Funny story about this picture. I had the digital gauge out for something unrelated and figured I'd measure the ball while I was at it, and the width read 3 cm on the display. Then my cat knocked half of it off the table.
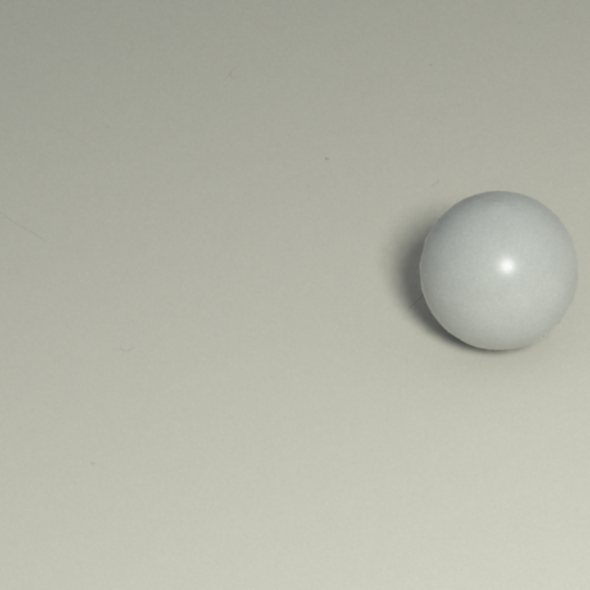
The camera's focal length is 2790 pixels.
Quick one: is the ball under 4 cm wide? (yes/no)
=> Yes.
